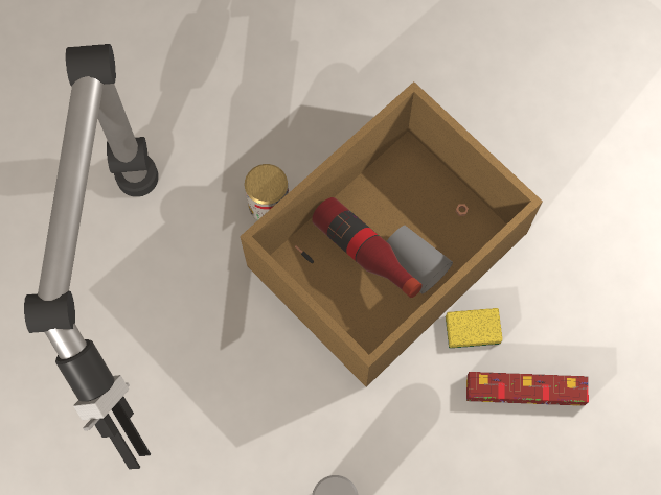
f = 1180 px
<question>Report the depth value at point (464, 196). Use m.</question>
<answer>The camera is 2.11 meters from point (464, 196).</answer>
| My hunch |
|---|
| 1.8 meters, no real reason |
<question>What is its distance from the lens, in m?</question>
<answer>That's 2.11 meters.</answer>
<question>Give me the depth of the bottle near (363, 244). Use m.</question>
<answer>It's 1.99 meters away.</answer>
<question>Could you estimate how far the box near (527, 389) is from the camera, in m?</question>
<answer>The box near (527, 389) sits about 1.97 meters away.</answer>
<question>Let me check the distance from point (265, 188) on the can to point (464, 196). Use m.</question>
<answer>Roughly 0.37 meters in a straight line.</answer>
